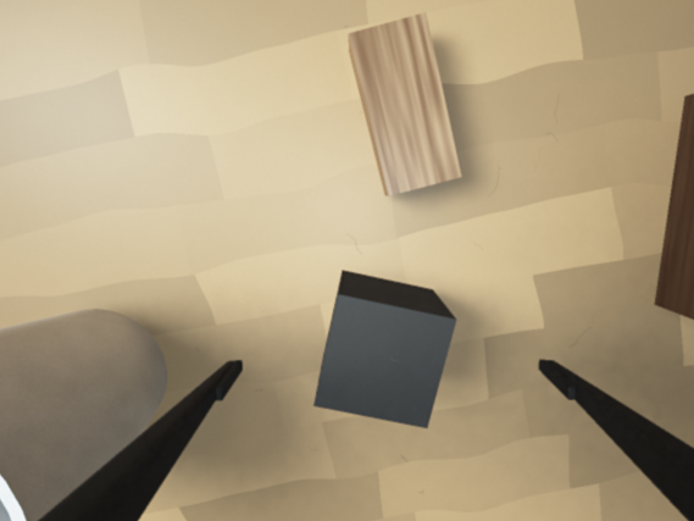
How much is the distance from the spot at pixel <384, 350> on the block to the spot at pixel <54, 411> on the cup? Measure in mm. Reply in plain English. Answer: They're about 97 mm apart.
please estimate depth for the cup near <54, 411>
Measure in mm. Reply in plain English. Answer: It's 112 mm away.
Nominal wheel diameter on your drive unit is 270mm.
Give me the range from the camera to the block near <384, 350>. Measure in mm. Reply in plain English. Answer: I'd estimate 135 mm.
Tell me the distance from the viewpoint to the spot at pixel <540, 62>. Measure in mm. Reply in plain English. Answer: Its depth is about 156 mm.
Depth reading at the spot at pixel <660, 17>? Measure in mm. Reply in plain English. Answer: That's 152 mm.
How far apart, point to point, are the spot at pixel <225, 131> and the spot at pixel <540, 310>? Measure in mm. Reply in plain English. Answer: Estimated: 158 mm.
